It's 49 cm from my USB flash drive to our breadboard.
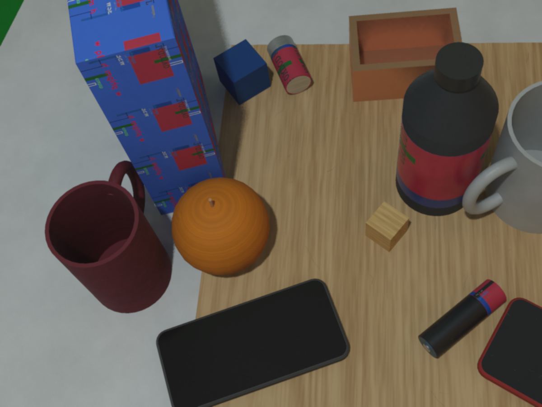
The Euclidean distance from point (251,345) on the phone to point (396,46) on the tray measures 30.9 cm.
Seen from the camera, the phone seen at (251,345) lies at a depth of 53.8 cm.
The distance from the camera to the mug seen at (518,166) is 50 cm.
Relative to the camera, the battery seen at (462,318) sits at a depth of 51.7 cm.
